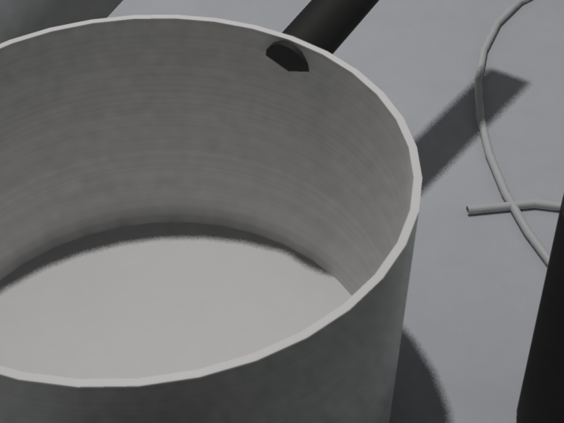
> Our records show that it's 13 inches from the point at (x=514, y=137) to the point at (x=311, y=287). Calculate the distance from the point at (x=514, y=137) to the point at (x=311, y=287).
13 inches
